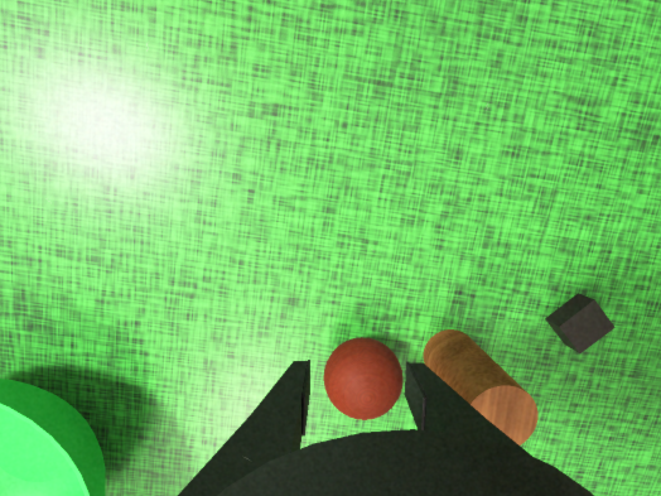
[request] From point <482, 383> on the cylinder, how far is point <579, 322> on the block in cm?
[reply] approx. 11.8 cm
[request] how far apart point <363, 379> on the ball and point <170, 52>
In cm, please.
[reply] approx. 25.1 cm
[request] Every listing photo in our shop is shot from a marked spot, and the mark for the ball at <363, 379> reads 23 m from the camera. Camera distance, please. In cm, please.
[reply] About 23 cm, going by the photo. Is 23 m a typo?
